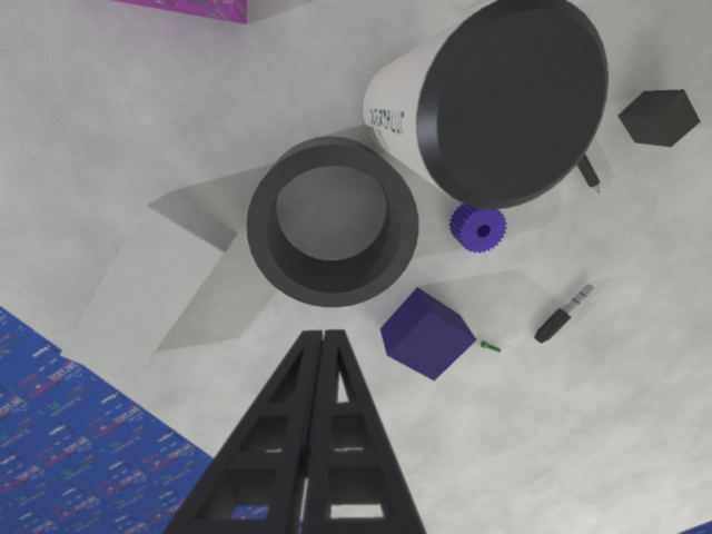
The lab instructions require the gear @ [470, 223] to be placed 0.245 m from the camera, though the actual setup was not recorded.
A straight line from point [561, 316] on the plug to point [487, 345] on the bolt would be 0.064 m long.
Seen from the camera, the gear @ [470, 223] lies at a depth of 0.222 m.
